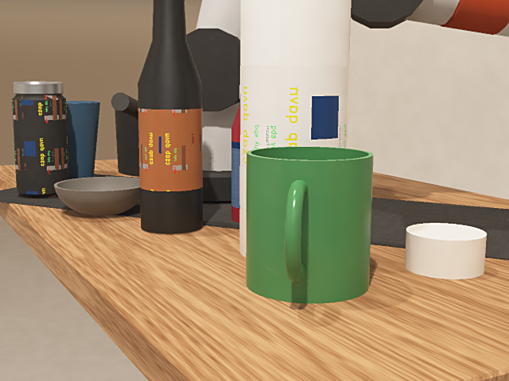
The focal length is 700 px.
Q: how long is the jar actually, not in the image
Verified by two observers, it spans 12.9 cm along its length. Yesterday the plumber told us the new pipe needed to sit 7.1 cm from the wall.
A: It's 12.9 cm long.
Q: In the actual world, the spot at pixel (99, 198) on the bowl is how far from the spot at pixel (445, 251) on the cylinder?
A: I get 33.7 cm.
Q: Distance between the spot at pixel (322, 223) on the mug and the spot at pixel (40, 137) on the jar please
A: 45 cm
